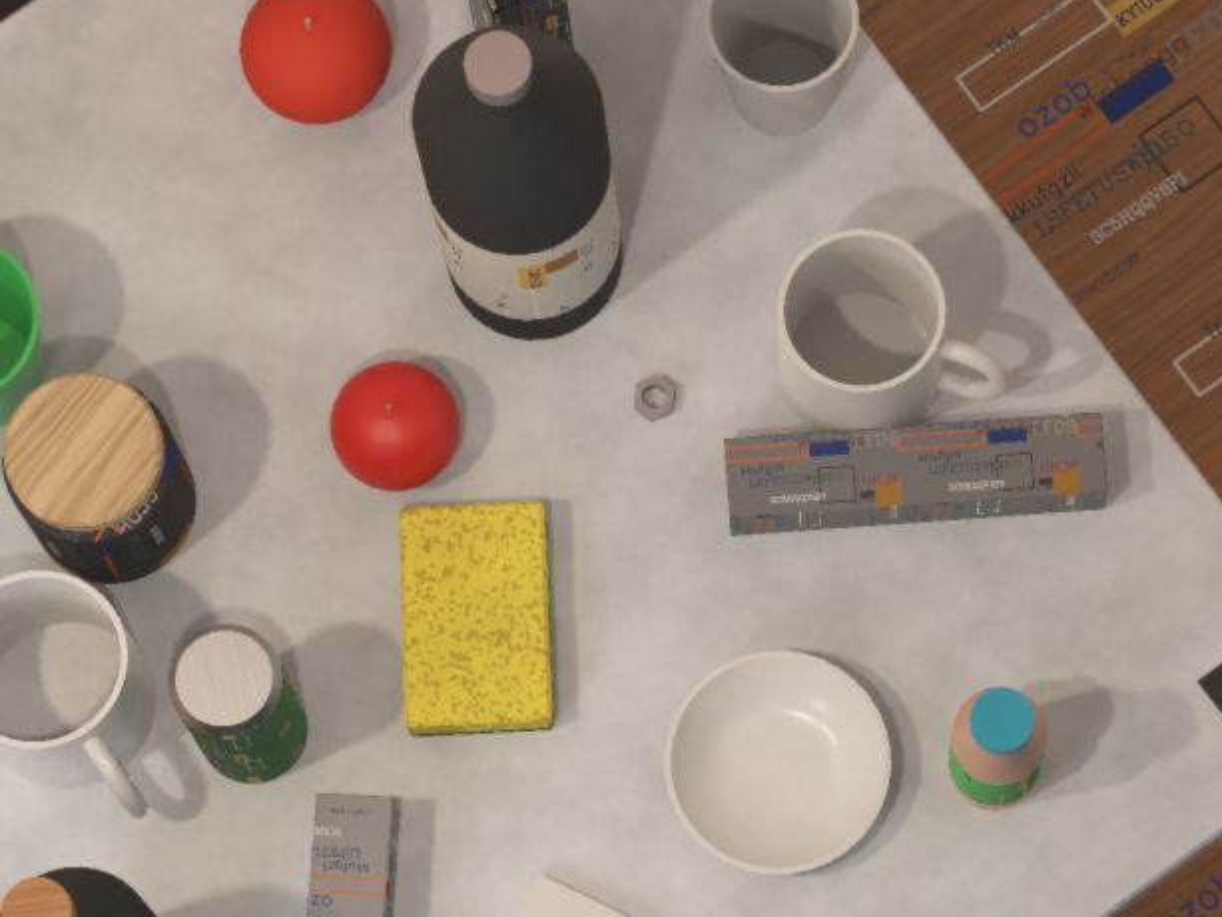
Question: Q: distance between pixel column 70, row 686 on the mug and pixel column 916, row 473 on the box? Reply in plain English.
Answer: Close to 0.43 m.

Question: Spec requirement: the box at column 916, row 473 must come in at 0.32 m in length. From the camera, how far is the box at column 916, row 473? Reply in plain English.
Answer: The camera is 2.53 m from the box at column 916, row 473.

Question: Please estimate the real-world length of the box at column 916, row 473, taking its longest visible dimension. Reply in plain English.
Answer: Estimated 0.18 m.

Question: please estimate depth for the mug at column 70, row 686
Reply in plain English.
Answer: 2.54 m.

